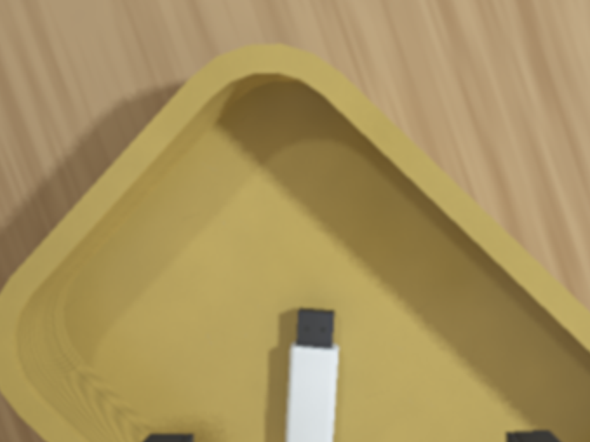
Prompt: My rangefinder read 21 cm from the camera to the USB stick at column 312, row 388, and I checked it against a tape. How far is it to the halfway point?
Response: 10.5 cm

